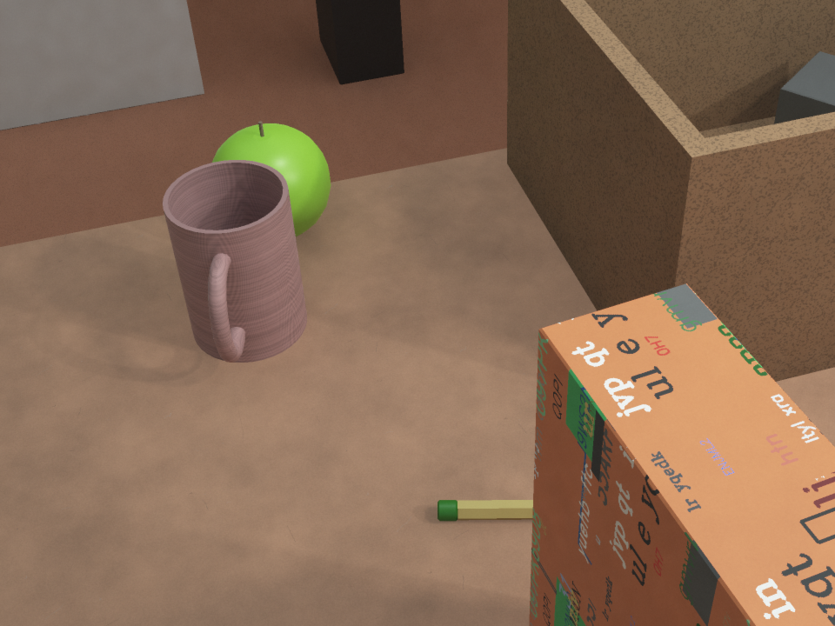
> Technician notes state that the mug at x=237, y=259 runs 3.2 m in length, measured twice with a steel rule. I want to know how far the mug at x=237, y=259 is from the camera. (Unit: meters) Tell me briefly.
0.637 m.
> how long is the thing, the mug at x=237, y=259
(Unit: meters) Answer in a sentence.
That 3.2 m doesn't fit this picture. I'd estimate 0.12 m.
